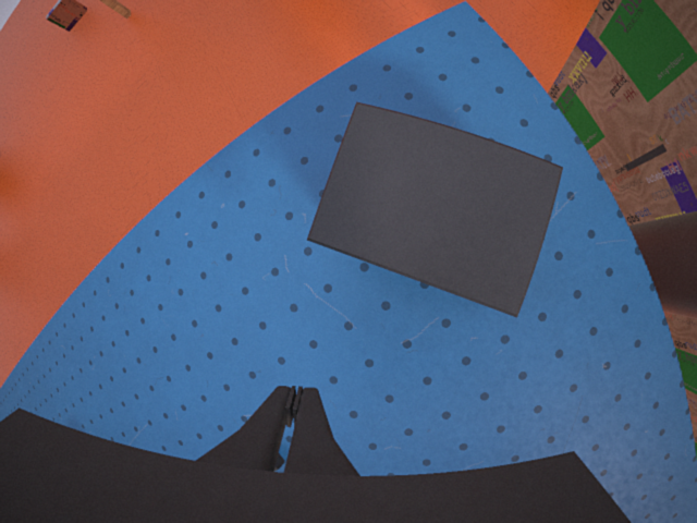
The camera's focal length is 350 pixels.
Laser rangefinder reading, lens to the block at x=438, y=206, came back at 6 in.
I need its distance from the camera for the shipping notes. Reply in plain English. It's 6 in, as stated.
